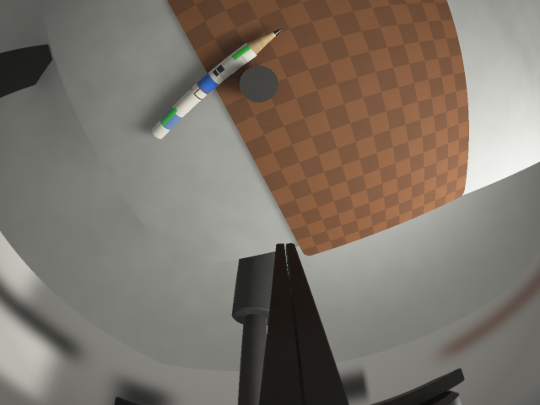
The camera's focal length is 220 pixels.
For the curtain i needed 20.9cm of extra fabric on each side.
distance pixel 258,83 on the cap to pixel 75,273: 280.2cm
